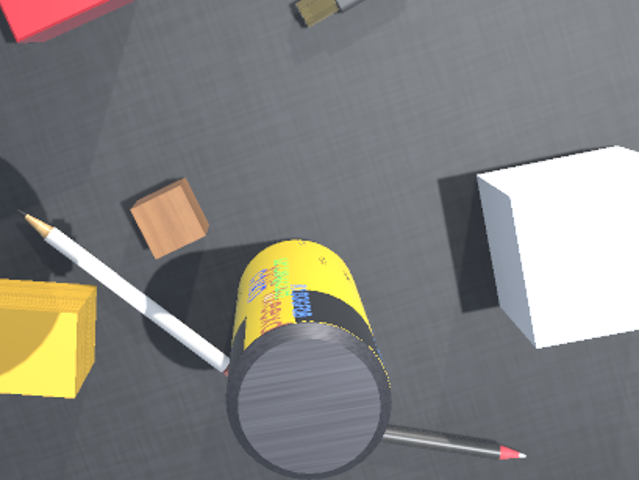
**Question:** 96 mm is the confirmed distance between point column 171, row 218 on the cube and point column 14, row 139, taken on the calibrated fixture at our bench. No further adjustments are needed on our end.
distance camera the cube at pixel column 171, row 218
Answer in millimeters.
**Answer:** 463

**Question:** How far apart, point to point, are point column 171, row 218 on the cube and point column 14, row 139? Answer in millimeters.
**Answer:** 96

